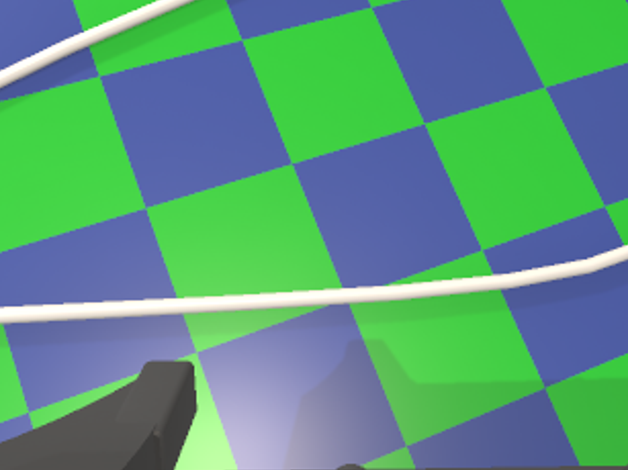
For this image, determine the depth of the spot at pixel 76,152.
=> Somewhere near 10.4 inches.
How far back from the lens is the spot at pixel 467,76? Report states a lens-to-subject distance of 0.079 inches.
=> That 0.079 inches doesn't fit this picture. I'd estimate 11.3 inches.
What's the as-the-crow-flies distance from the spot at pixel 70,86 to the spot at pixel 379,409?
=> Roughly 4.7 inches in a straight line.
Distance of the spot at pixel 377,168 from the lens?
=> 10.8 inches from the camera.
